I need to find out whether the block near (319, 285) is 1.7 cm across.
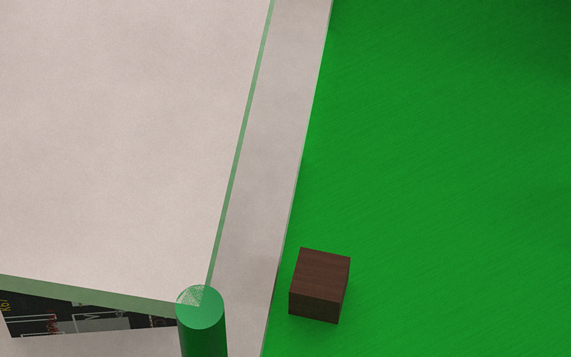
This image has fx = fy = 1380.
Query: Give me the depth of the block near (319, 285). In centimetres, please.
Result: 73.6 cm
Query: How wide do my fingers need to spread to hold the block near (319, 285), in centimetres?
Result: 2.9 cm
